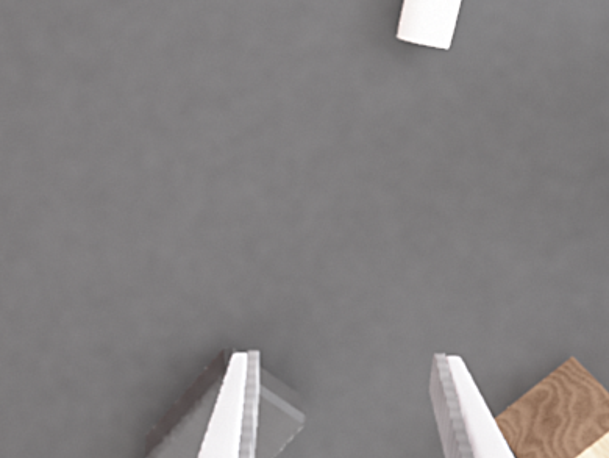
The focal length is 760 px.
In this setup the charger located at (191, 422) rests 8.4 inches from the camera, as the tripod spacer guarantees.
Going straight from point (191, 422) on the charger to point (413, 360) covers 2.8 inches.
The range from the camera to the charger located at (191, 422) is 8.4 inches.
